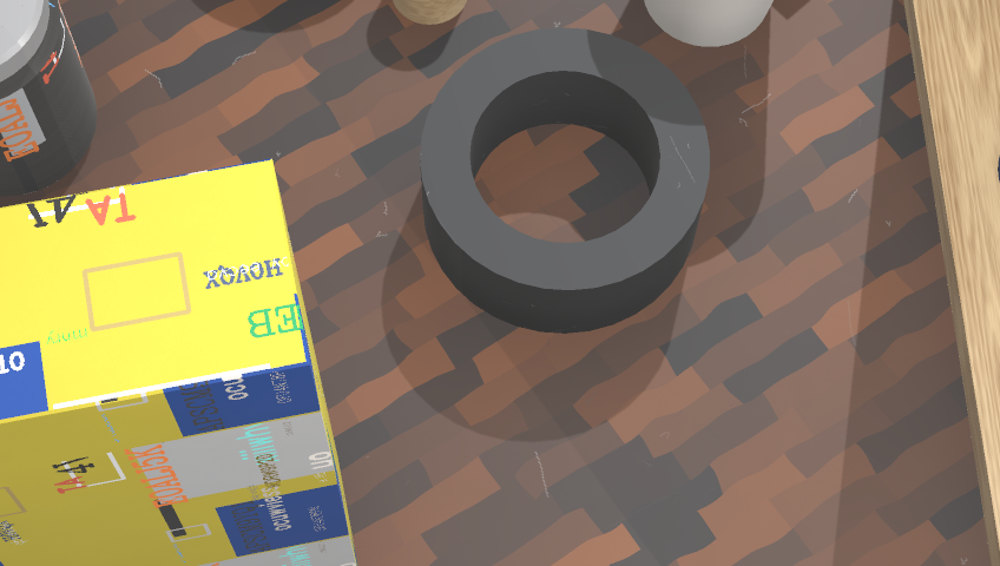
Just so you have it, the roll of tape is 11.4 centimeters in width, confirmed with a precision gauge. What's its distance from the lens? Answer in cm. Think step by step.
Real span = 11.4 cm, as given
Endpoints: (421, 180), (708, 180)
Apparent span = 708 - 421 = 287 px
Focal length ~ 2020 px
Depth = focal length * real span / apparent span = 2020 * 11.4 / 287 = 80.2 cm
